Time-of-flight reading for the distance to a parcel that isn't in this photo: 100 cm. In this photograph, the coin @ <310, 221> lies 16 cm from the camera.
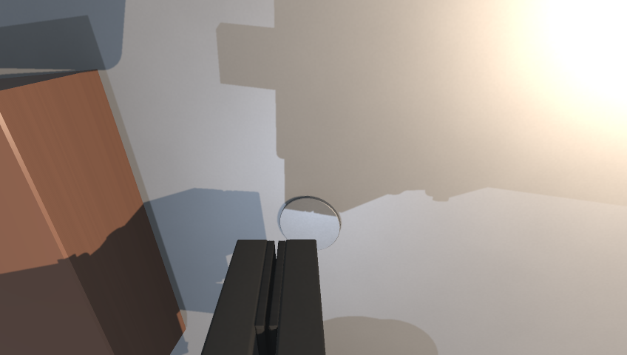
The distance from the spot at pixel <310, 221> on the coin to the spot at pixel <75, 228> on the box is 9 cm.
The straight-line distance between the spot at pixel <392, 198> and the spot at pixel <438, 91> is 5 cm.
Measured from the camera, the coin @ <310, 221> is 16 cm away.
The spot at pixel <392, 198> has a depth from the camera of 15 cm.
